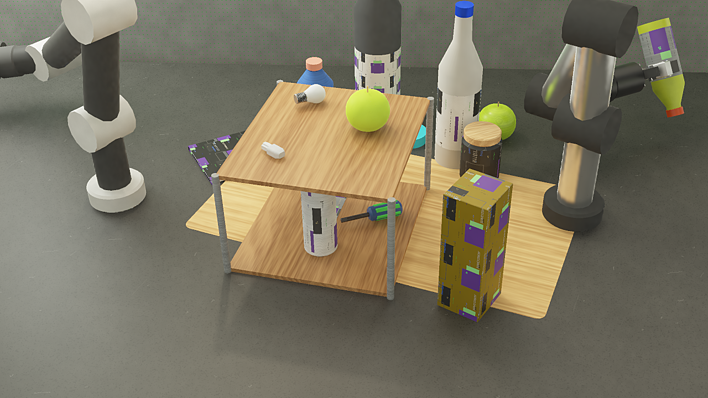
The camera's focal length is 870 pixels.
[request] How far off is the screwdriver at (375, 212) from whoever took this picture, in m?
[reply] Depth: 1.42 metres.
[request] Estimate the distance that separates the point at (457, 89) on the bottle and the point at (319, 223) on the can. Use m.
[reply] Estimated: 0.36 metres.
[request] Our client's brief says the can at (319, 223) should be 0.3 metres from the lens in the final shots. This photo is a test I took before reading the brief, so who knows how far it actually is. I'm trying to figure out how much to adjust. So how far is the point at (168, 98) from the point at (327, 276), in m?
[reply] approx 0.68 metres
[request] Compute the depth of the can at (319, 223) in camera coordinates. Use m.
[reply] Roughly 1.32 metres.
